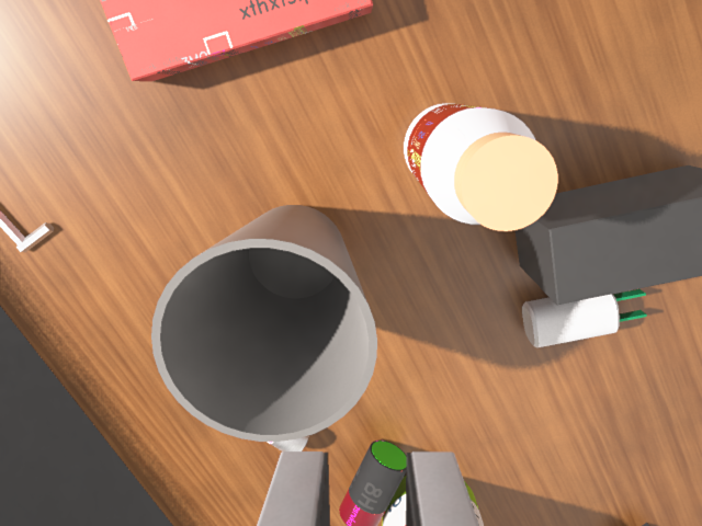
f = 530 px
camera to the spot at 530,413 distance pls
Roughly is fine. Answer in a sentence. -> The z-distance from the camera to the spot at 530,413 is 32 centimetres.
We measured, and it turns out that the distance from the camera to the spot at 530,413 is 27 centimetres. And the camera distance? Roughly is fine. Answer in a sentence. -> The z-distance from the camera to the spot at 530,413 is 27 centimetres.
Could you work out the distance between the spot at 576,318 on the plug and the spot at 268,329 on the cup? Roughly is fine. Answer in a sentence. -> Taking depth into account, the spot at 576,318 on the plug and the spot at 268,329 on the cup are 14 centimetres apart.
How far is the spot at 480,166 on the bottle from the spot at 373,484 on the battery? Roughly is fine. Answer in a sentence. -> In the real scene, the spot at 480,166 on the bottle and the spot at 373,484 on the battery are separated by 18 centimetres, point to point.
